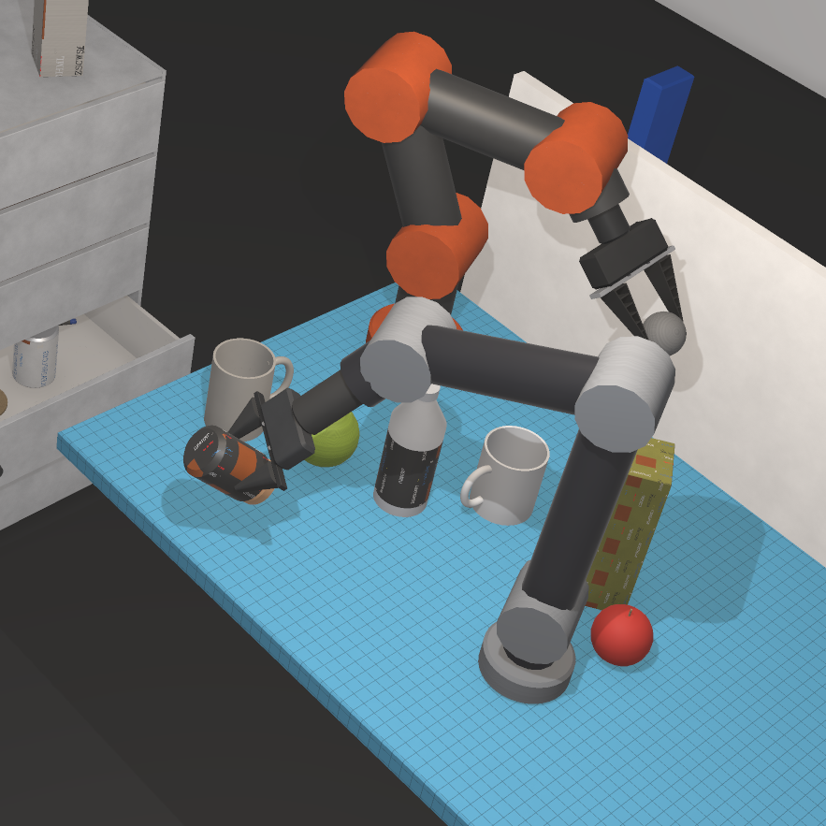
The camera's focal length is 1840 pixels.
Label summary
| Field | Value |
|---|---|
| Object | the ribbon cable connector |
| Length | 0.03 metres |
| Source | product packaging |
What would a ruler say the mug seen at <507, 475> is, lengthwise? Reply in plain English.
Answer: The longest visible dimension of the mug seen at <507, 475> is 0.12 metres.
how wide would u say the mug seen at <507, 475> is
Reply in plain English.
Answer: Width-wise, the mug seen at <507, 475> comes in at 0.08 metres.
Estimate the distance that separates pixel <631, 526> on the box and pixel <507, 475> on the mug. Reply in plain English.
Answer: Pixel <631, 526> on the box and pixel <507, 475> on the mug are 0.19 metres apart.
